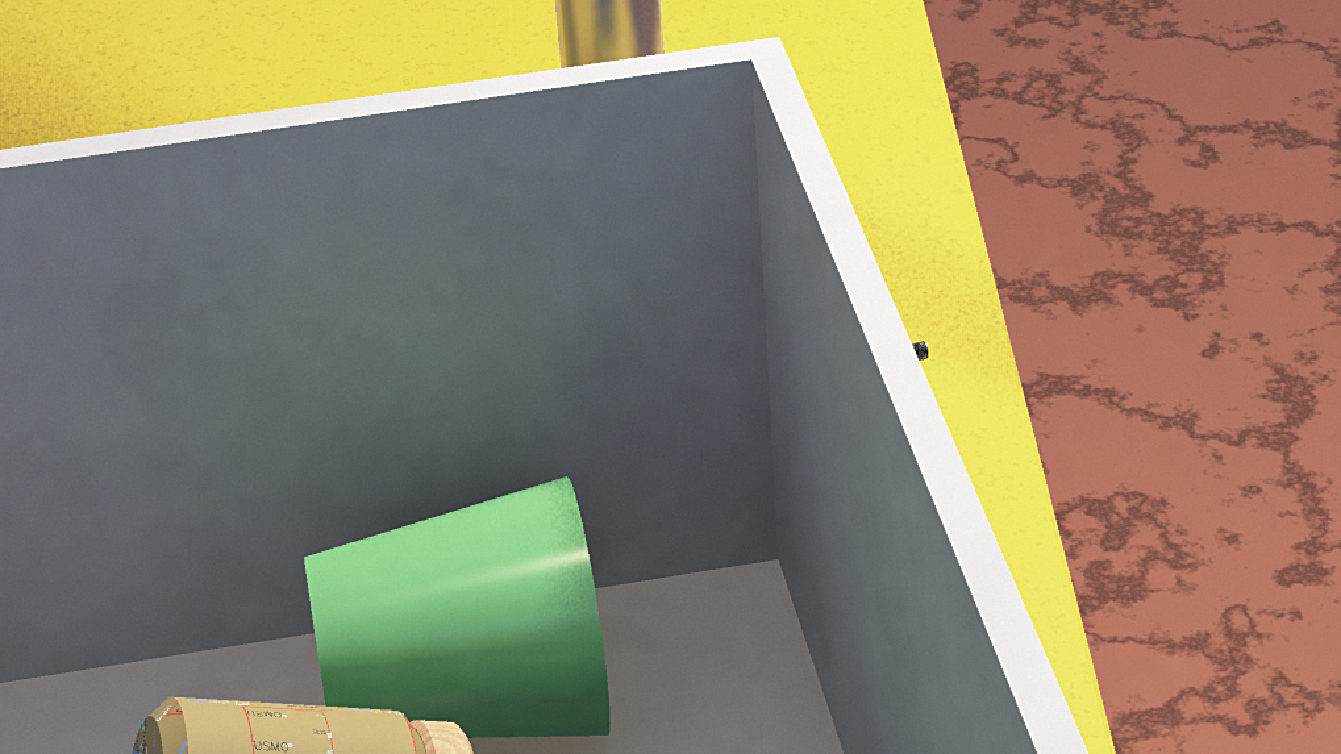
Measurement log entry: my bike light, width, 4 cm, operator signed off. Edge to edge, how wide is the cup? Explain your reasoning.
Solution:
Distance ≈ 110.7 cm
Edge pixels: (318, 645), (596, 604)
Span in the image = √((596 − 318)² + (645 − 604)²) = 281 px
Focal length ≈ 3300 px
True span = distance × span in the image ÷ focal length = 110.7 × 281 ÷ 3300 = 9.4 cm
